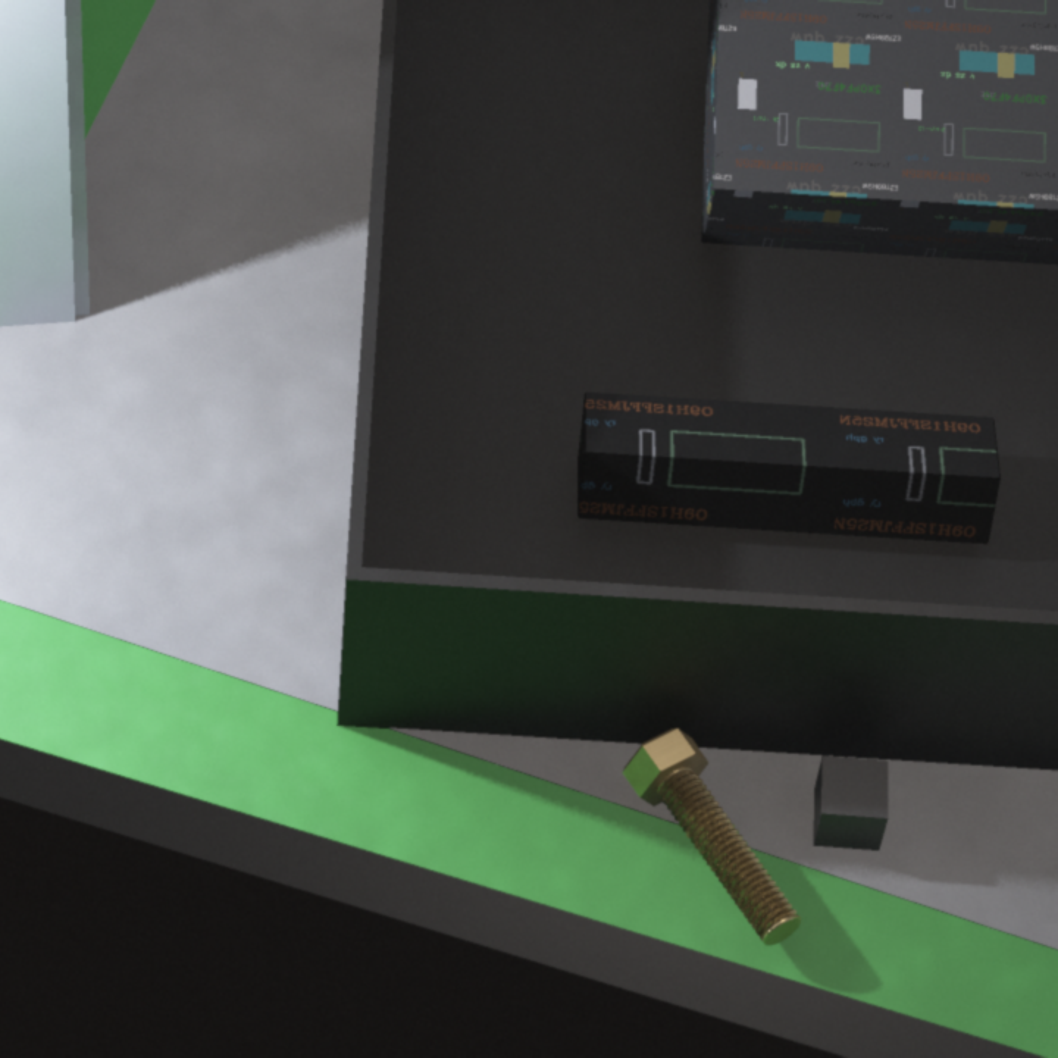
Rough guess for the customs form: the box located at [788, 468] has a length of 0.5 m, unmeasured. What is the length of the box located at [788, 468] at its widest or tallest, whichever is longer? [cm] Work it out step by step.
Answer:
Depth: about 195.6 cm
Endpoints: (578, 455), (1000, 481)
Apparent size = sqrt((1000 - 578)^2 + (481 - 455)^2) = 423 px
Focal length: about 4370 px
True size = depth * apparent size / focal length = 195.6 * 423 / 4370 = 18.9 cm
